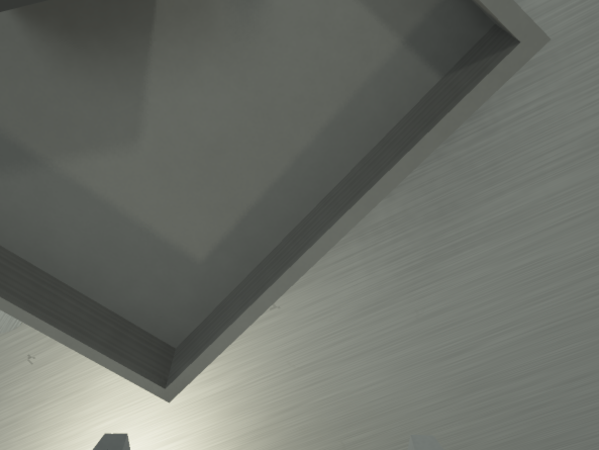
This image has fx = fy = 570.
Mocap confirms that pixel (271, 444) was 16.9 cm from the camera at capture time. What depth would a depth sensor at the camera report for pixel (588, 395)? 15.8 cm from the camera.
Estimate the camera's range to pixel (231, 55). That's 10.8 cm.
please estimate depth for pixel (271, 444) The camera is 16.9 cm from pixel (271, 444).
